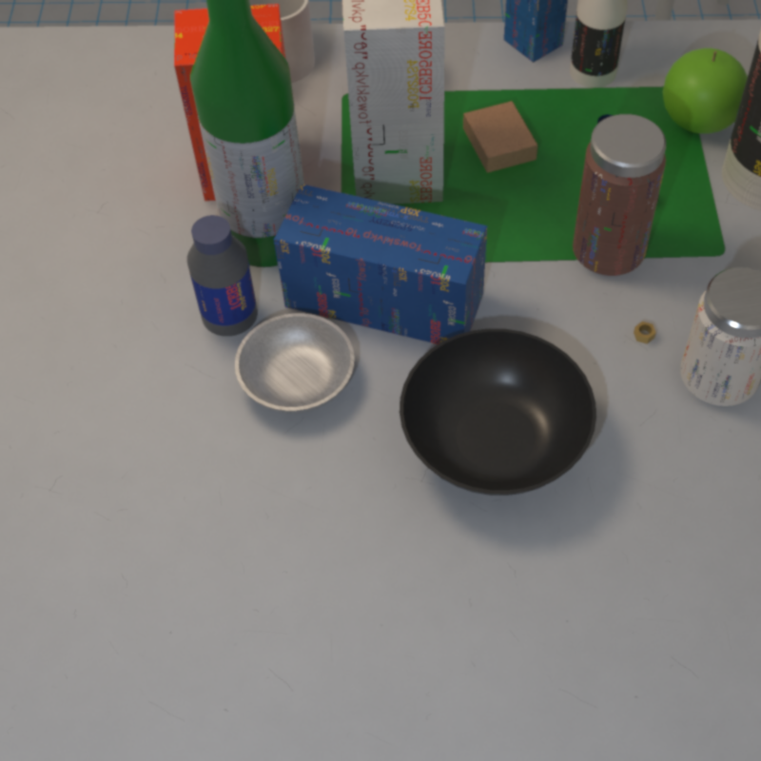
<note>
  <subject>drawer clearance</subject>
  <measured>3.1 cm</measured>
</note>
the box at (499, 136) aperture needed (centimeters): 5.5
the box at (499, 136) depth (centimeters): 113.2
